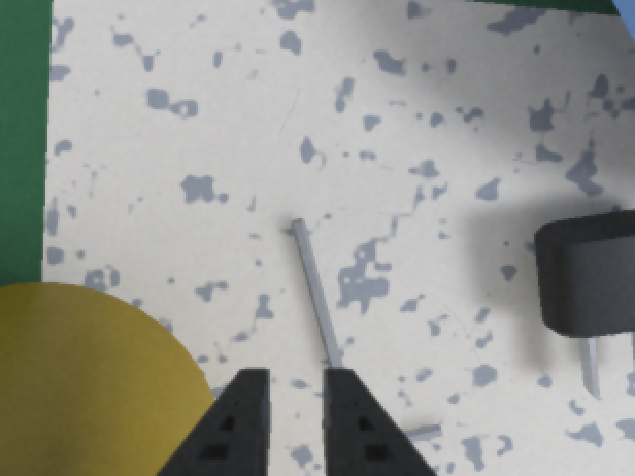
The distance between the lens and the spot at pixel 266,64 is 0.165 metres.
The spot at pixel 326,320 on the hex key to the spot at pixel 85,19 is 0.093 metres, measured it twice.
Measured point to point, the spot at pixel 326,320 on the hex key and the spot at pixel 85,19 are 0.093 metres apart.
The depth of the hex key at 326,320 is 0.177 metres.
